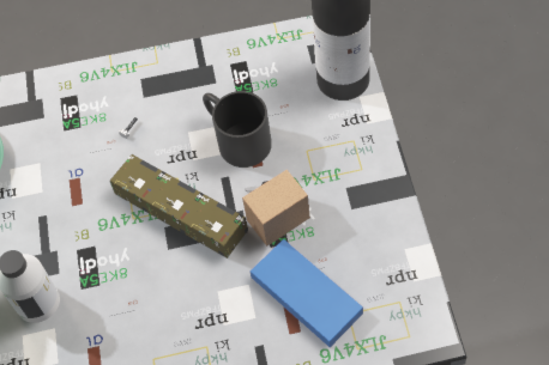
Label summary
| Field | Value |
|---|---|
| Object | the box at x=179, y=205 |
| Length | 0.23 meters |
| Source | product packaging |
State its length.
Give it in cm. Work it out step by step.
Actual size ≈ 23.0 cm (from the question)
So the length is 23.0 cm.
